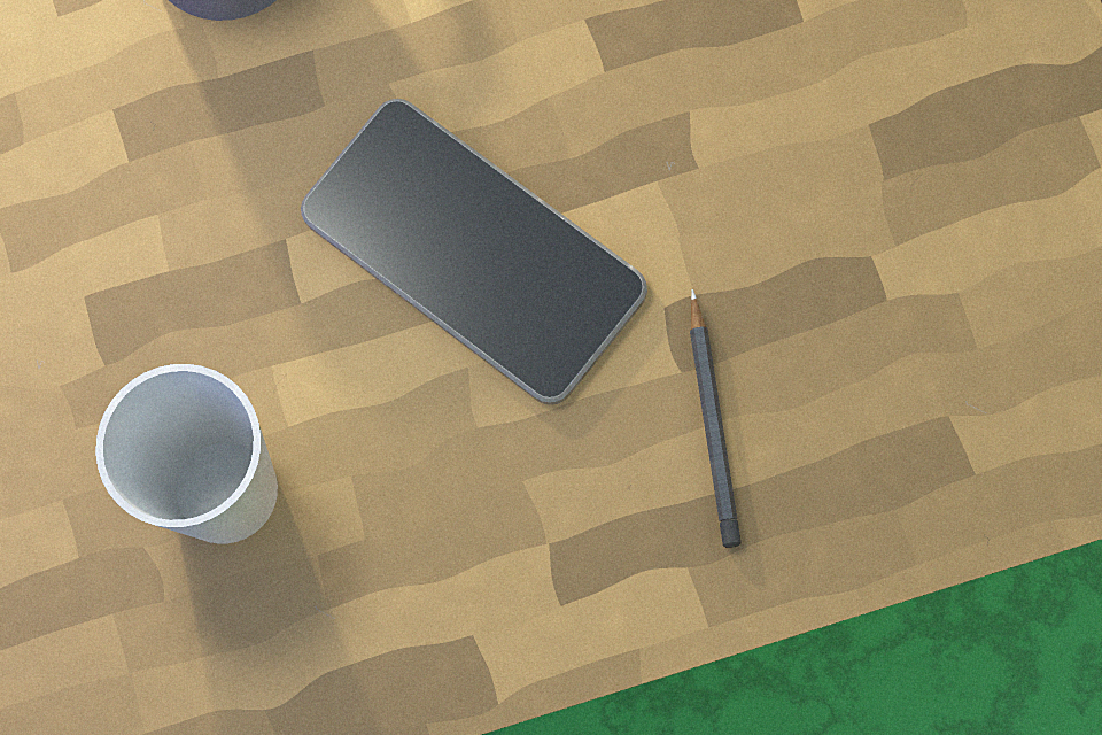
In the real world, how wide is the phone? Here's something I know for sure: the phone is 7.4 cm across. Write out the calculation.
Real size = 7.4 cm (your figure)
So the width is 7.4 cm.
